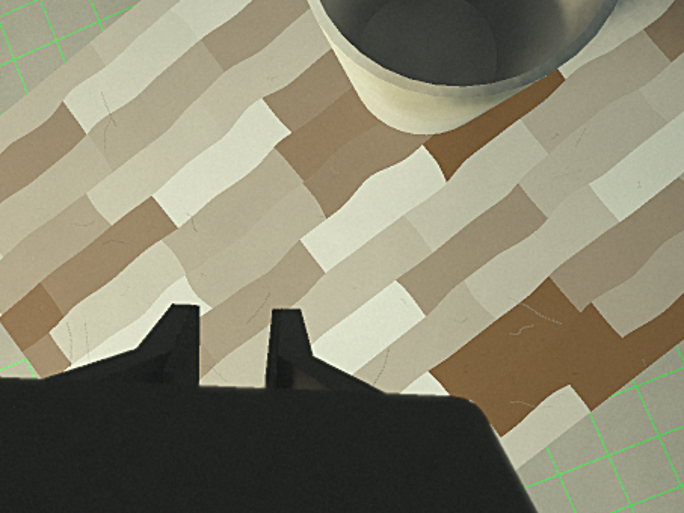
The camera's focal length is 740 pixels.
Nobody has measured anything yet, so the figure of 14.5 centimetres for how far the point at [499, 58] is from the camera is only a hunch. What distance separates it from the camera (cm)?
29.6
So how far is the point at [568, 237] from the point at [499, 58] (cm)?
7.6
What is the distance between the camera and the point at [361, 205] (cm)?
30.2
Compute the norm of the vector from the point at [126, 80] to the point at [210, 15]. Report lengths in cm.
4.5
